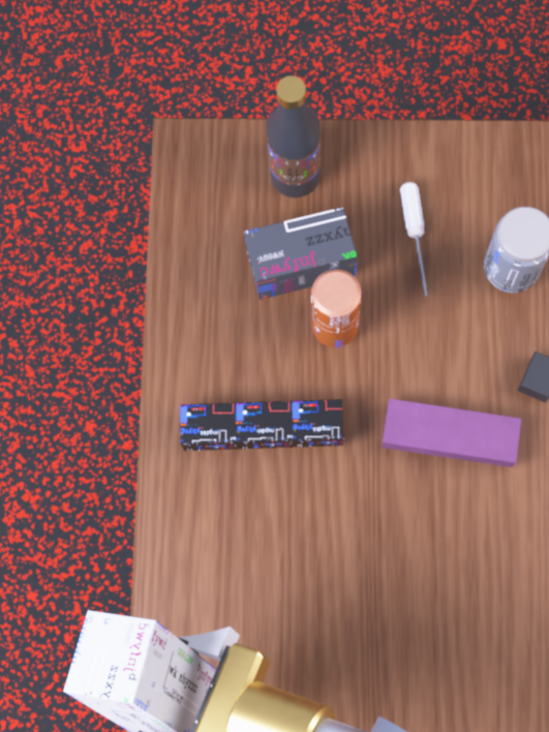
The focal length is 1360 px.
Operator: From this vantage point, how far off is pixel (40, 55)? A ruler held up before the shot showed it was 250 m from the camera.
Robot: About 250 cm, going by the photo. Is 250 m a typo?
